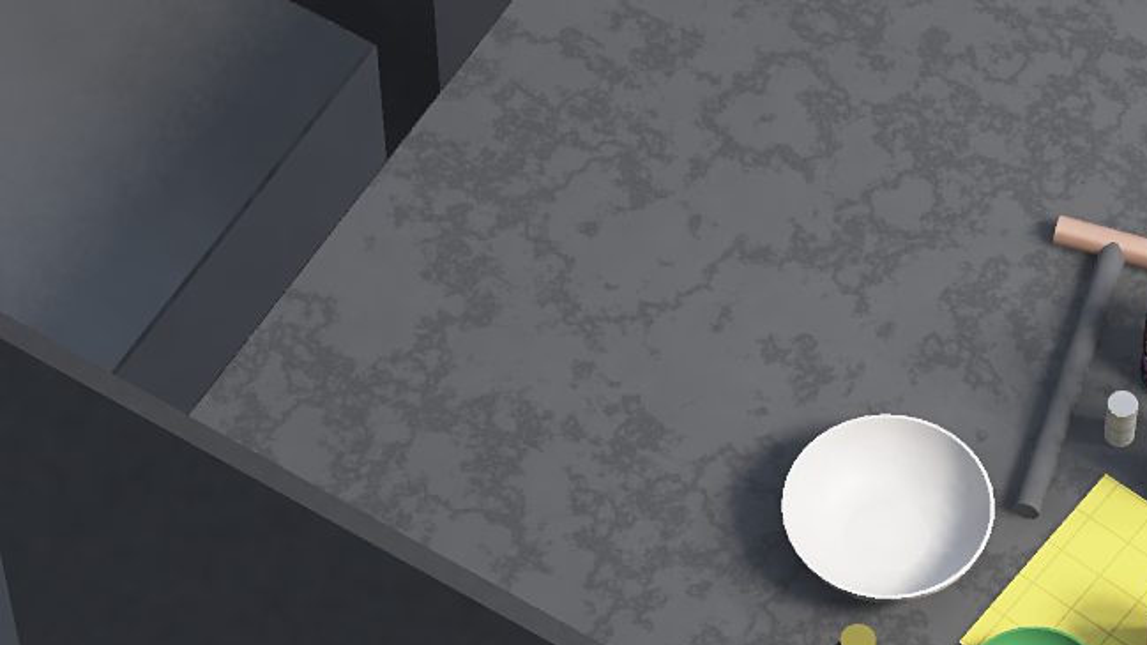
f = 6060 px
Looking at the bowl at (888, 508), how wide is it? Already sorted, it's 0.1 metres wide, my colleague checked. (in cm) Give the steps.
Physical span = 10.0 cm (from the question)
No estimate is needed, so the answer is 10.0 cm.
